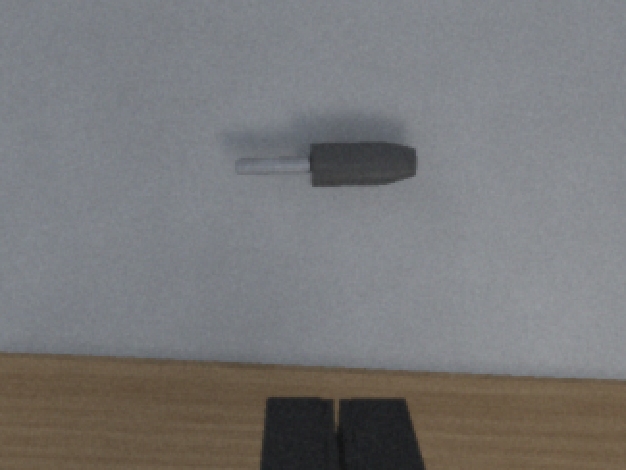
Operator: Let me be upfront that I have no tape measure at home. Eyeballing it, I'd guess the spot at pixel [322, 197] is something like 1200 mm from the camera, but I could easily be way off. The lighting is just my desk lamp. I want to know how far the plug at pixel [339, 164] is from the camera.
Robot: 202 mm
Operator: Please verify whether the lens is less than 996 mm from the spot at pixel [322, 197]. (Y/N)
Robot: Y
